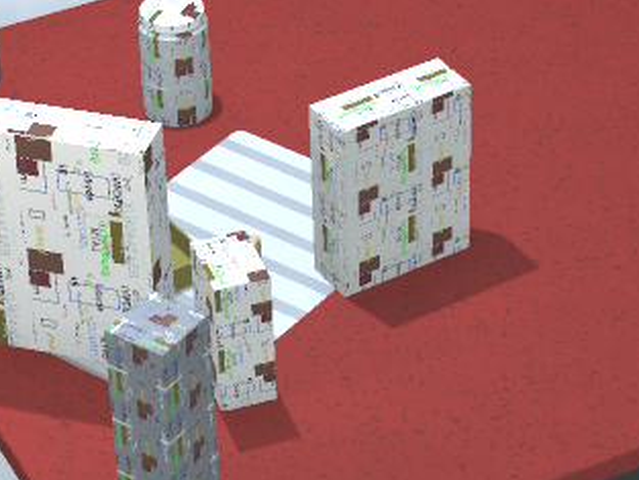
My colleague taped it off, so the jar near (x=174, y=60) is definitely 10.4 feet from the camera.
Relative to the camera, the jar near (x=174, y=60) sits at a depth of 10.4 feet.
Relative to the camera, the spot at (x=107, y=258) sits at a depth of 9.2 feet.
